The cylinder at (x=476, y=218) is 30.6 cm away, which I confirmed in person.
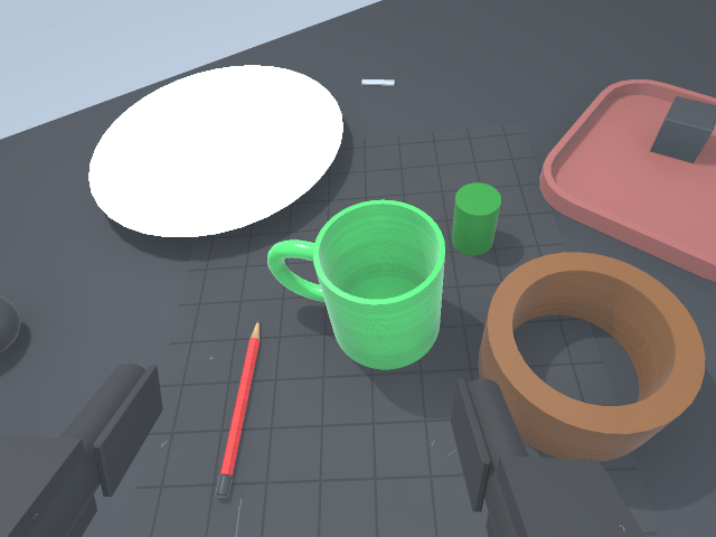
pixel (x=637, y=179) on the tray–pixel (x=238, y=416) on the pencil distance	32.1 cm
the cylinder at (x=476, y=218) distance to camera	30.6 cm
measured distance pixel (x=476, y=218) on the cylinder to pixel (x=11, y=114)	230.5 cm
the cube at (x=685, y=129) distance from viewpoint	34.6 cm
